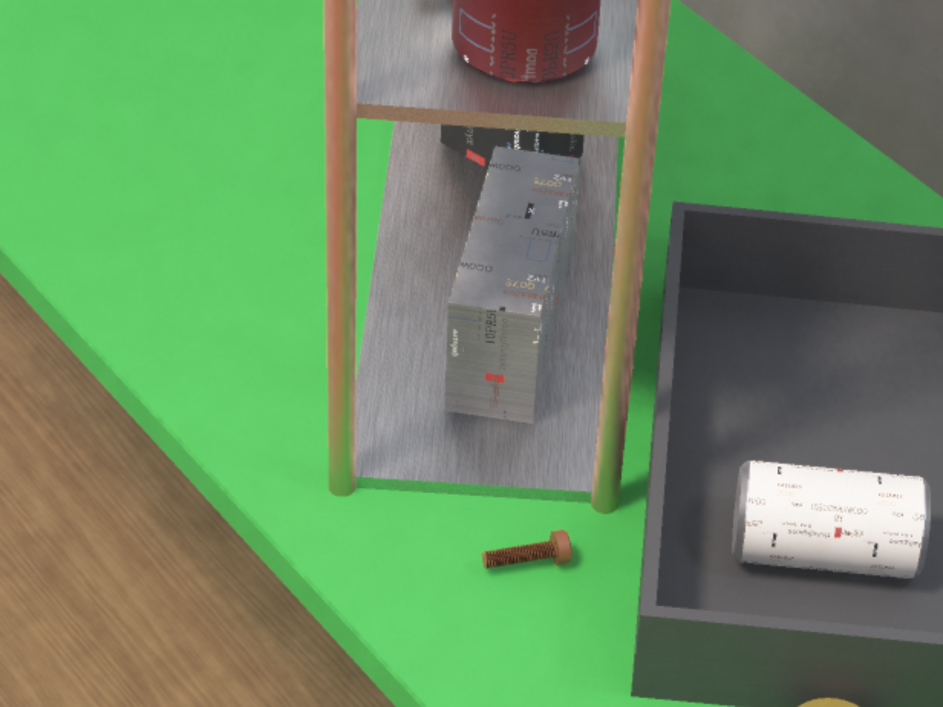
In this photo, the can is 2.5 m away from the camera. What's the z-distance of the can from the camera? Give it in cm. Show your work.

Depth = 250.0 cm (your figure)
So the depth is 250.0 cm.
